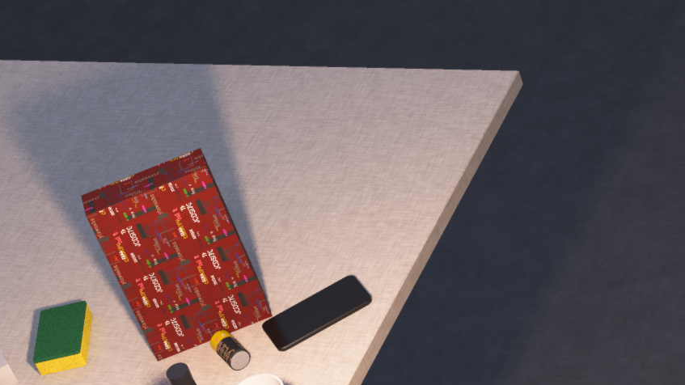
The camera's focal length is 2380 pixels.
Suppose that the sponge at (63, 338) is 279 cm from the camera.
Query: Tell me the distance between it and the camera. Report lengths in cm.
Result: 279 cm
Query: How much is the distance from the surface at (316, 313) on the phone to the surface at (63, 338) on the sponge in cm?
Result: 31 cm
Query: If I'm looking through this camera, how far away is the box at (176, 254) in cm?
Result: 265 cm
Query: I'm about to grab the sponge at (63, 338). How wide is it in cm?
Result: 7 cm
